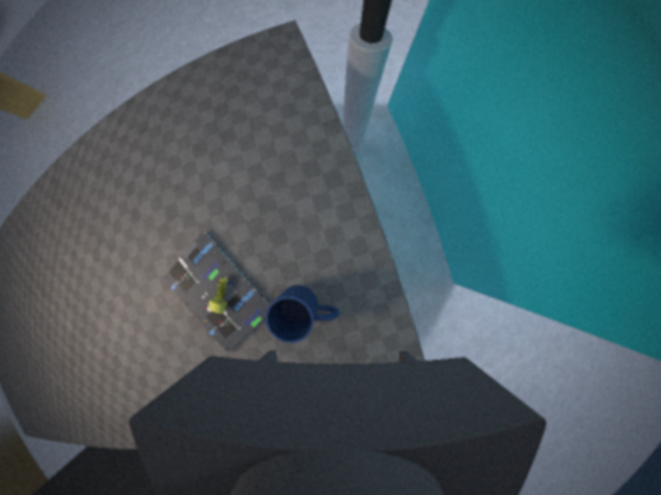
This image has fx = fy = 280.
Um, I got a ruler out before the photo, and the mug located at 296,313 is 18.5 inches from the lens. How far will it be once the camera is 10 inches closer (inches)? 8.5 inches.
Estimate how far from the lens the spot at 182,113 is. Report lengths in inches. 18.5 inches.
